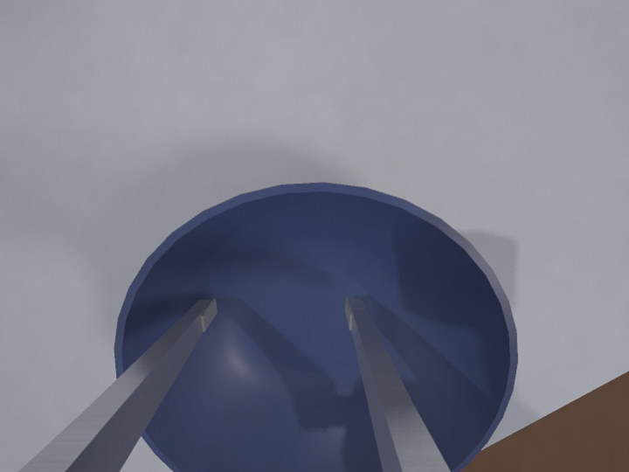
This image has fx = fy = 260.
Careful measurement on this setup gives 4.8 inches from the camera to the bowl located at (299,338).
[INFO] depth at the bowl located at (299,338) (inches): 4.8
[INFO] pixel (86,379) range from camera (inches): 5.2
